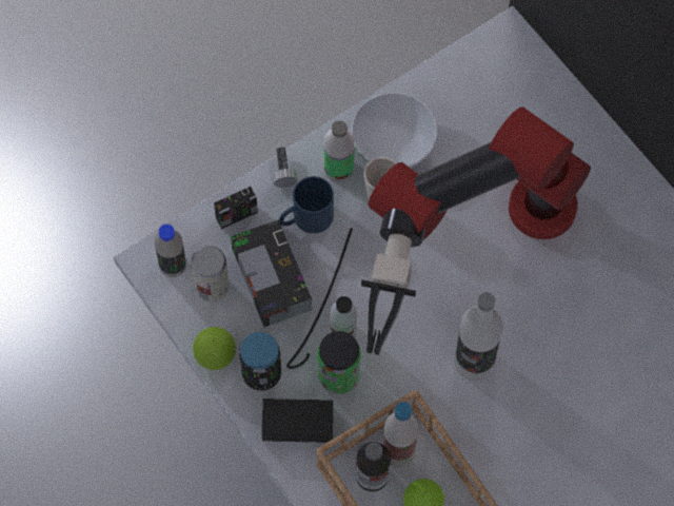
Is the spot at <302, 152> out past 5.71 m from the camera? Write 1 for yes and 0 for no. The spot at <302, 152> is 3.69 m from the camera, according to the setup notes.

0

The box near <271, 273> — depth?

roughly 3.52 m

